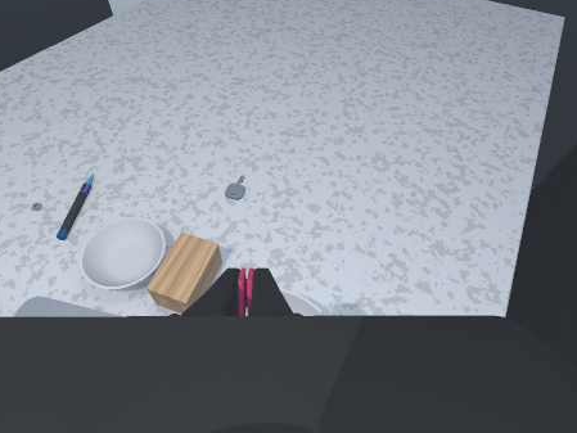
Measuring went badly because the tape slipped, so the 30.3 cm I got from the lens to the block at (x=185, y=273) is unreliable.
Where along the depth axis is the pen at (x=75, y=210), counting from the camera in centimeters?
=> 41.9
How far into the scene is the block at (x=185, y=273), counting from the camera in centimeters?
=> 34.1
